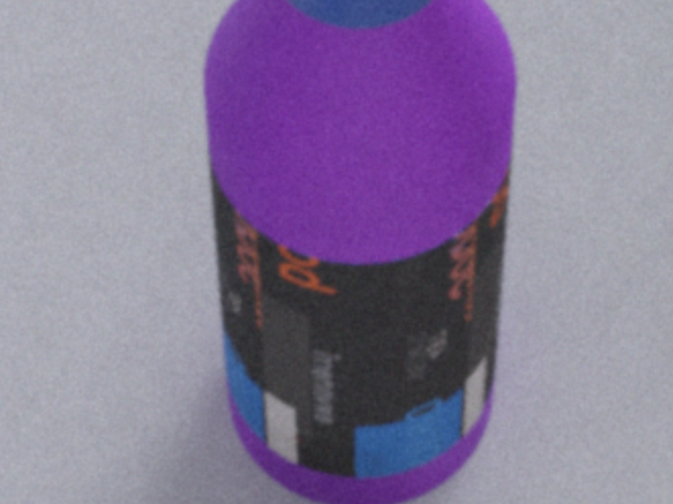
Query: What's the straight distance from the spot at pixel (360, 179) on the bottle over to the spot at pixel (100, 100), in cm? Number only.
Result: 16.5
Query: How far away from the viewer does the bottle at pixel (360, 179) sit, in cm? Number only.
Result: 55.1
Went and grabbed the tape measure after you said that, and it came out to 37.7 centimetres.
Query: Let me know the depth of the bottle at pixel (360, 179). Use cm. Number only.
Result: 37.7
